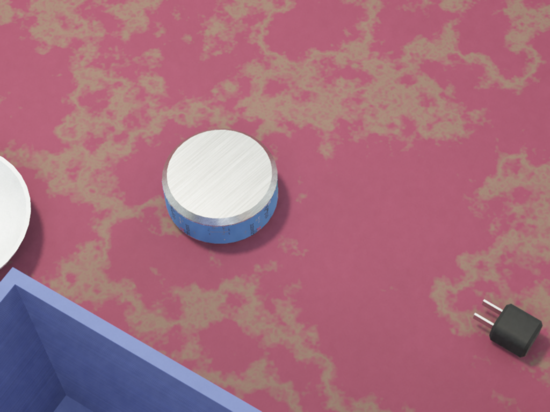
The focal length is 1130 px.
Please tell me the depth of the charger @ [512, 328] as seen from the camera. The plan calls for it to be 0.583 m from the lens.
0.775 m
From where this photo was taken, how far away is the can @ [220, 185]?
0.823 m
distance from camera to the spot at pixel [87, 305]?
0.813 m
